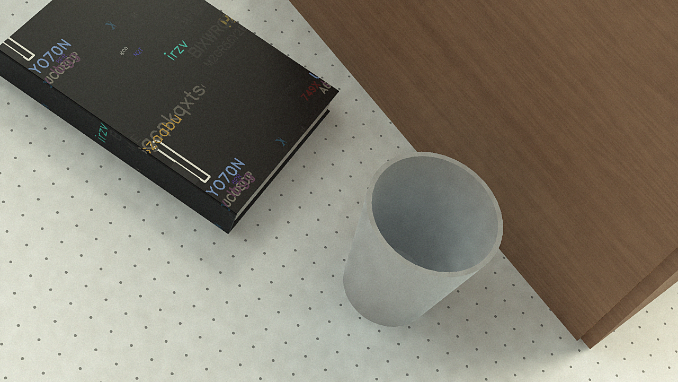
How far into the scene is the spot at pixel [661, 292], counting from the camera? 73.1cm
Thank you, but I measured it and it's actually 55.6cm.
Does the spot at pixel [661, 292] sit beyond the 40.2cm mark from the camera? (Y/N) Y
